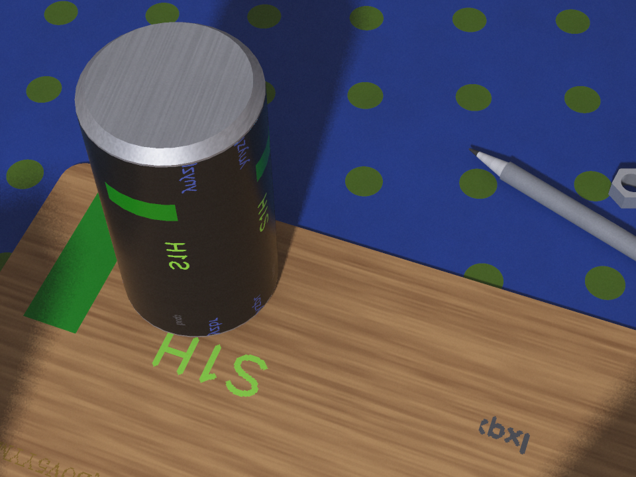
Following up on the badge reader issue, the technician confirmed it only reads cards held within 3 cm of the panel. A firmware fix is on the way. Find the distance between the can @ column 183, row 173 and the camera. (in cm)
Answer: 39 cm
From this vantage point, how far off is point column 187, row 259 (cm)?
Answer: 43 cm
